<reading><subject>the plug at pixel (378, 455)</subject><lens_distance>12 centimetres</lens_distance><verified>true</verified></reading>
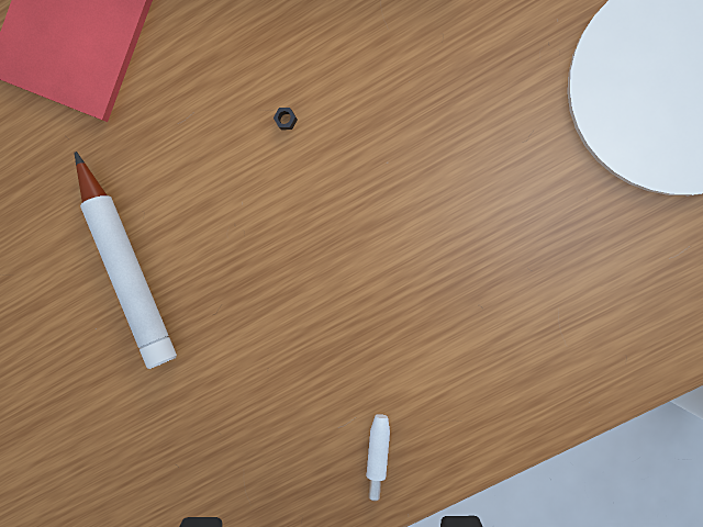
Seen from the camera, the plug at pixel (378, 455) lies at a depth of 12 centimetres.
